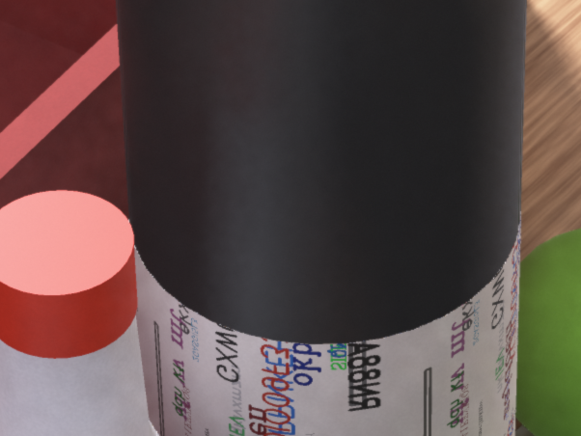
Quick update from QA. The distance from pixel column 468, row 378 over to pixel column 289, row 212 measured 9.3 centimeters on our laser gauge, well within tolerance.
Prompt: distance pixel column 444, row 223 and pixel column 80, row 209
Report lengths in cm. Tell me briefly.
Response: 12.5 centimeters

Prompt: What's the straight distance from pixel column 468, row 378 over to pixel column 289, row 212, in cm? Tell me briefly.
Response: Straight line: 9.3 centimeters.

